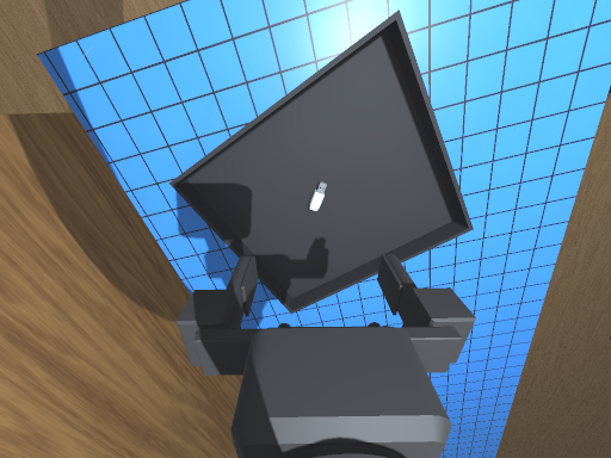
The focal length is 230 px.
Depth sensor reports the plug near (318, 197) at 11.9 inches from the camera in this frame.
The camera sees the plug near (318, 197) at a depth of 11.9 inches.
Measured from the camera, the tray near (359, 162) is 11.6 inches away.
